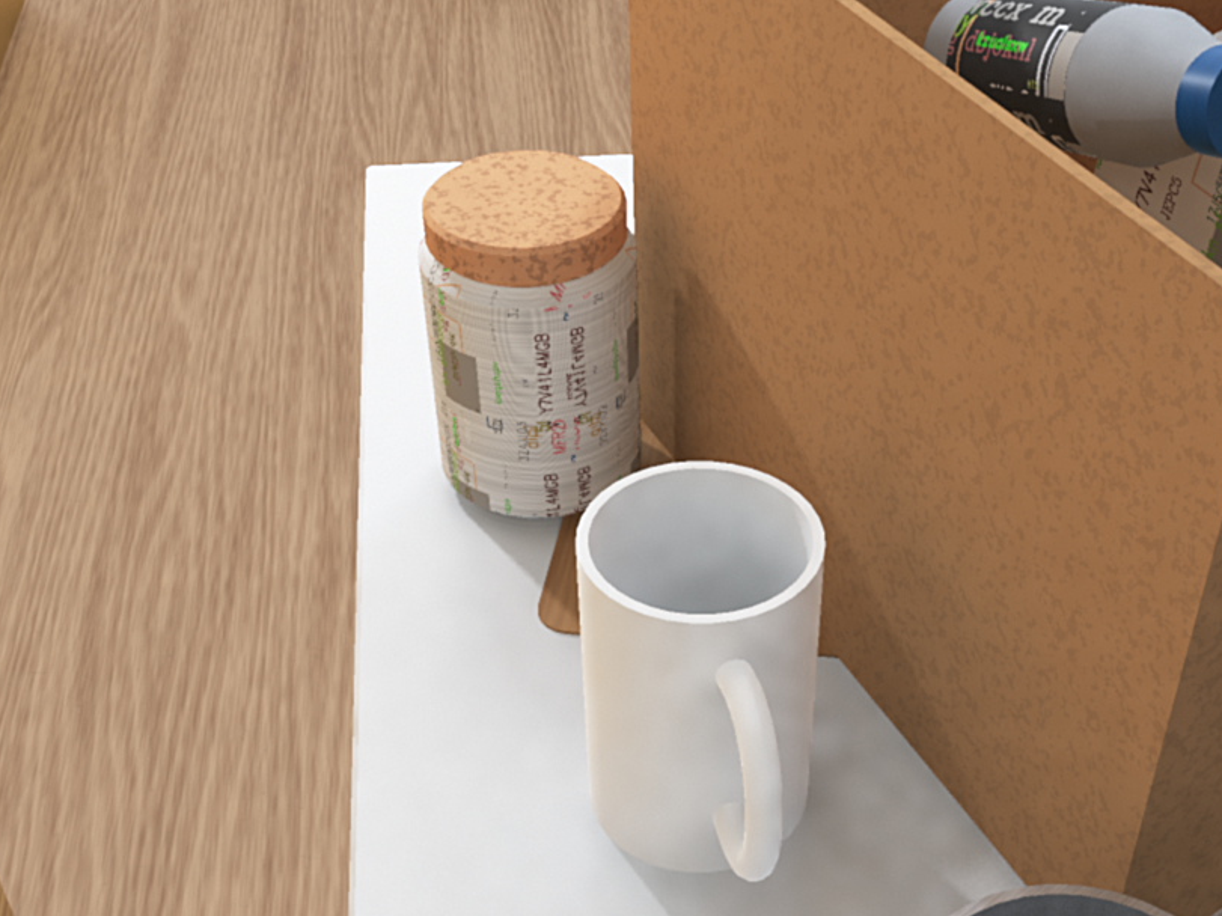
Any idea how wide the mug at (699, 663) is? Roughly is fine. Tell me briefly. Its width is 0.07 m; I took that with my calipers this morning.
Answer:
0.07 m wide.
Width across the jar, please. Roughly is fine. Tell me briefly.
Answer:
0.08 m wide.
